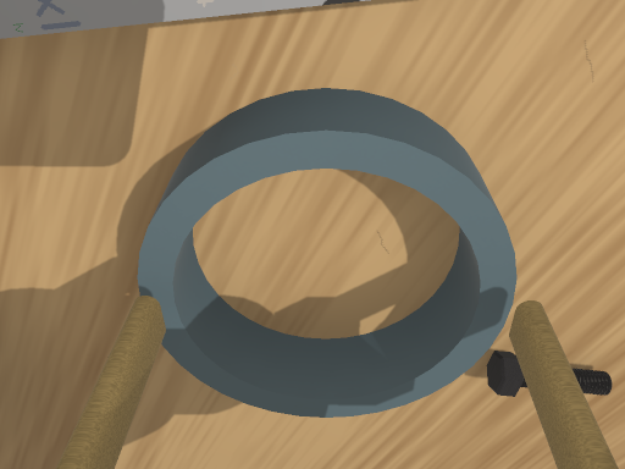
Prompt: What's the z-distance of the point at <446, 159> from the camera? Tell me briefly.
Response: 112 mm, roughly.

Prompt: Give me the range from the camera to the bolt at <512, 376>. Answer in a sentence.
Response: The depth is 167 mm.

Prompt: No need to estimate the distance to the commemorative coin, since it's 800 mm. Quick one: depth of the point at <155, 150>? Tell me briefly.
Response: Roughly 136 mm.

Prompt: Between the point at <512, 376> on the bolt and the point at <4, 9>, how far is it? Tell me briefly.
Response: 165 mm or so.

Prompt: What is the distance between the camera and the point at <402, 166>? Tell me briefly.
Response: 111 mm.

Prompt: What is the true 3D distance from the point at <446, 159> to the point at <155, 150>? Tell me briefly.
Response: Estimated: 73 mm.

